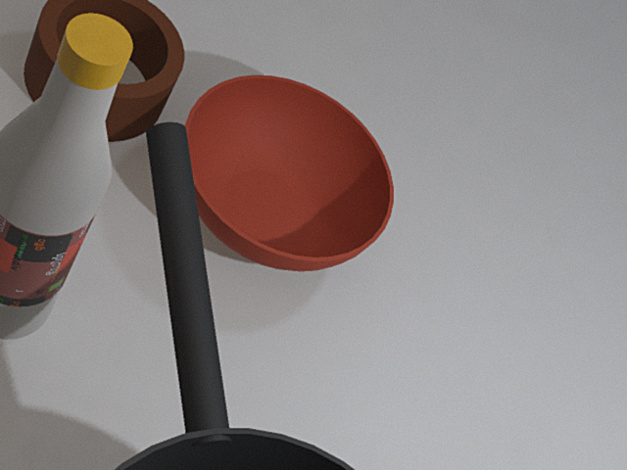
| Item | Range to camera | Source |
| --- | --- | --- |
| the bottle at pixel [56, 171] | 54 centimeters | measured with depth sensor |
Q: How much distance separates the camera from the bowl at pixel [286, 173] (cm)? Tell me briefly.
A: It's 80.9 centimeters away.
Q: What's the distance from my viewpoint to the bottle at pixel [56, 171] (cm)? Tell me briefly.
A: The answer is 54 centimeters.
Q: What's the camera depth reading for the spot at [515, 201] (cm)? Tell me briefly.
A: That's 89.8 centimeters.
